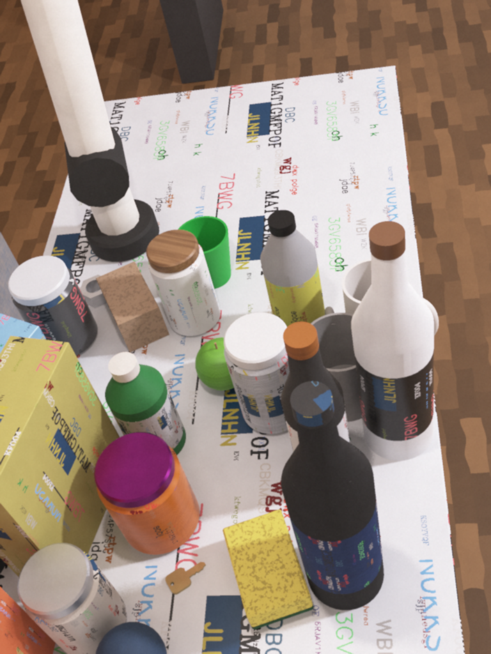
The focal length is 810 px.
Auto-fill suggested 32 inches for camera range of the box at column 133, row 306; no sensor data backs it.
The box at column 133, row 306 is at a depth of 40 inches.
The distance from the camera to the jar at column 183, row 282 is 38 inches.
